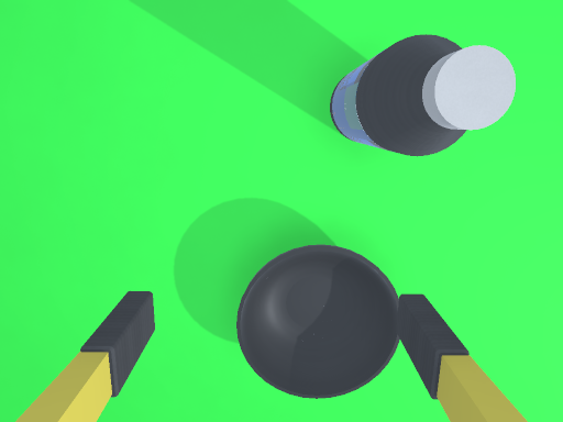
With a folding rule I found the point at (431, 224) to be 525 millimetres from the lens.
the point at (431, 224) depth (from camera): 525 millimetres
